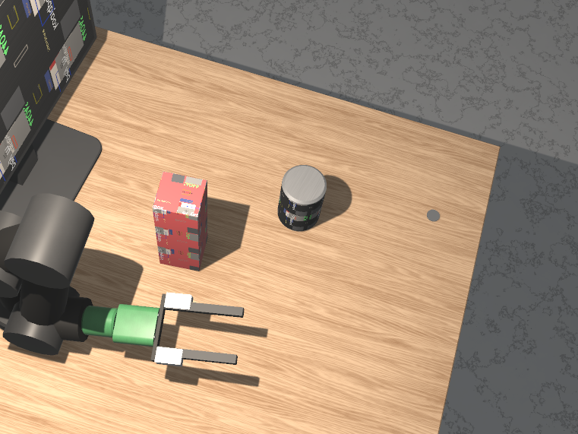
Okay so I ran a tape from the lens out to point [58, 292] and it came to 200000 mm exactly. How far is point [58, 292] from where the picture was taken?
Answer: That 200000 mm doesn't fit this picture. I'd estimate 1169 mm.
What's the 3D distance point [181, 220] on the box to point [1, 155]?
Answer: approx. 306 mm
